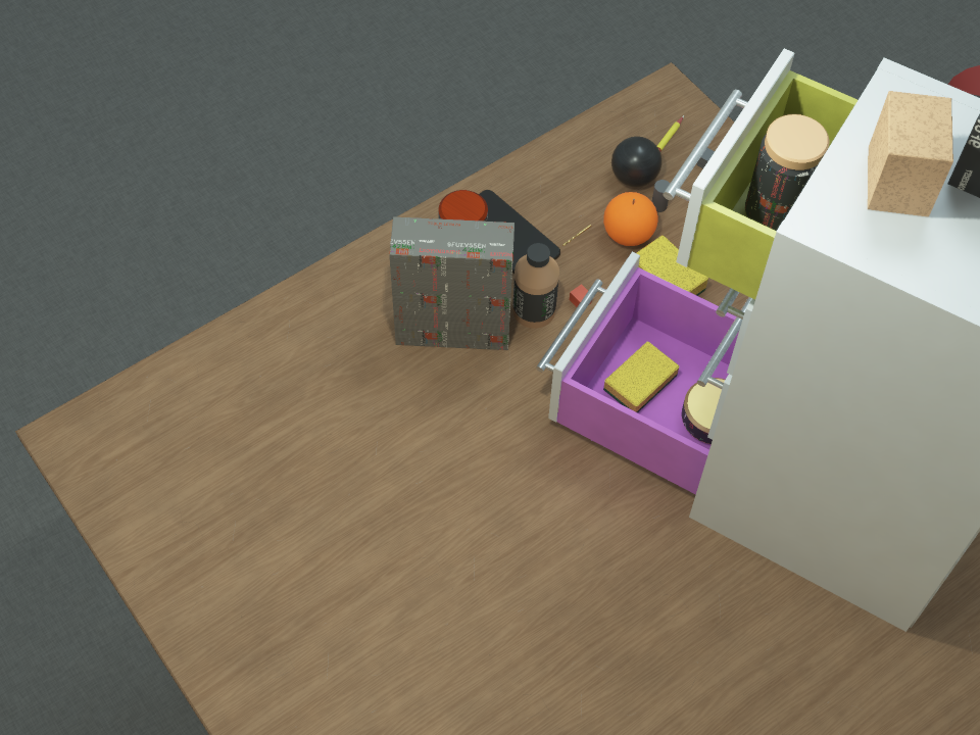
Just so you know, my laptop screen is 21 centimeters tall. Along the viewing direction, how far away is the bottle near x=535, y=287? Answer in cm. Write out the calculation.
True span ~ 5.8 cm
Endpoints: (513, 284), (557, 287)
Span in the image = sqrt((557 - 513)**2 + (287 - 284)**2) = 44 px
Focal length ~ 1470 px
Distance = focal length * true span / span in the image = 1470 * 5.8 / 44 = 193.8 cm
